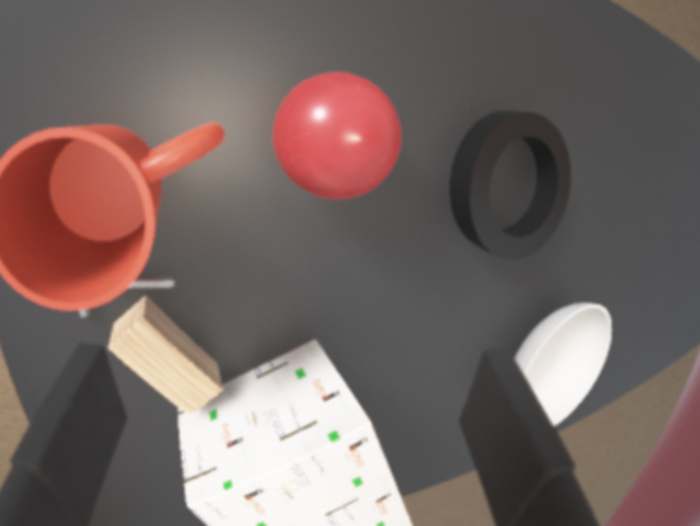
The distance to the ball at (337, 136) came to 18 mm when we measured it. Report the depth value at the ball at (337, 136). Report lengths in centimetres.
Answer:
18 mm can't be right. It looks like about 18 cm.
